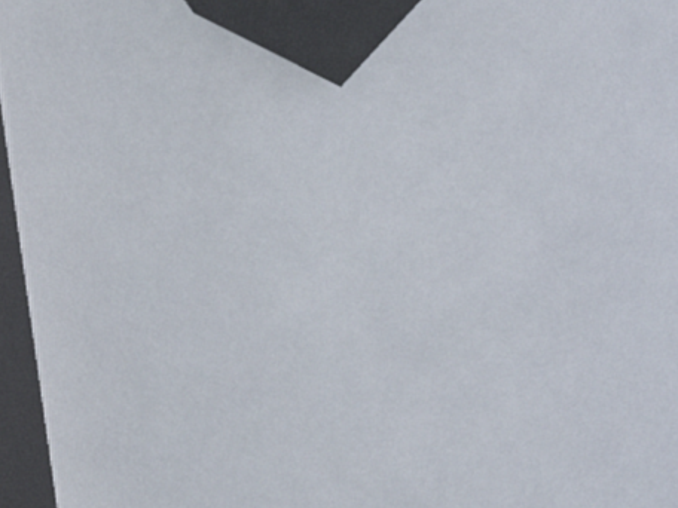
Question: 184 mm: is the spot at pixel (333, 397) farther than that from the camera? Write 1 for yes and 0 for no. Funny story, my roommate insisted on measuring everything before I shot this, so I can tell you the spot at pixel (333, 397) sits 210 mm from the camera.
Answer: 1.

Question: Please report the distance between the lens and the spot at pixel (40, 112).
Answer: Roughly 221 mm.

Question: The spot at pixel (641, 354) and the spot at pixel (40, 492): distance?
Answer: Roughly 448 mm.

